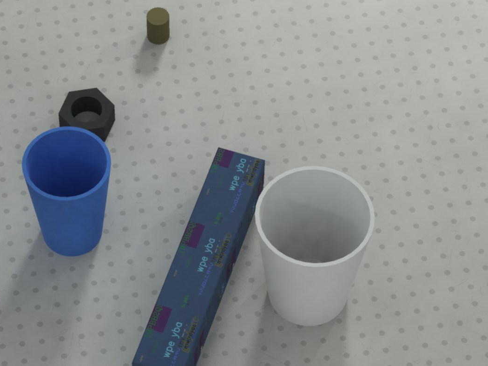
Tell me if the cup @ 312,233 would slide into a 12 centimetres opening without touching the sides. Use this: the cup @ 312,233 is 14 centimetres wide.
No
